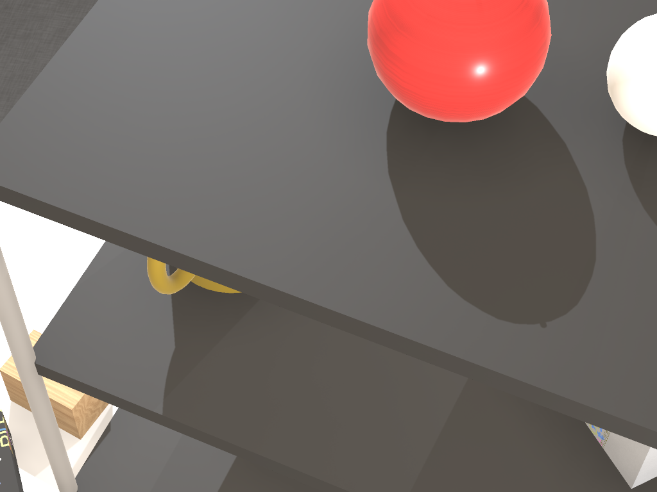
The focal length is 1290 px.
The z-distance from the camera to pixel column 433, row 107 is 22.6 inches.
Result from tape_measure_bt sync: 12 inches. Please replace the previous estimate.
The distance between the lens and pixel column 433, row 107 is 12 inches.
